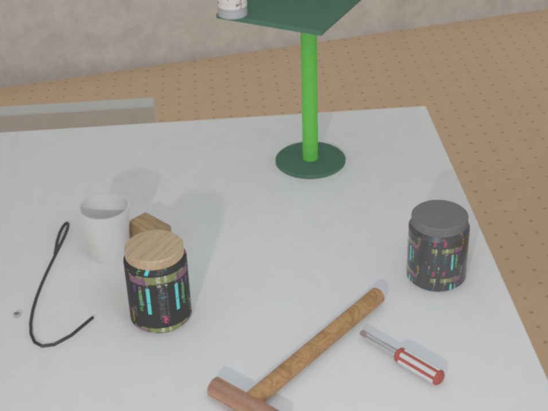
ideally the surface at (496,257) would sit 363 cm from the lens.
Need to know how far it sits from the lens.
277 cm.
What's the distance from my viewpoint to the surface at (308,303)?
It's 151 cm away.
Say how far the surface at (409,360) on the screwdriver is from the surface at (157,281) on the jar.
Straight line: 35 cm.
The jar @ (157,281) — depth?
Close to 141 cm.
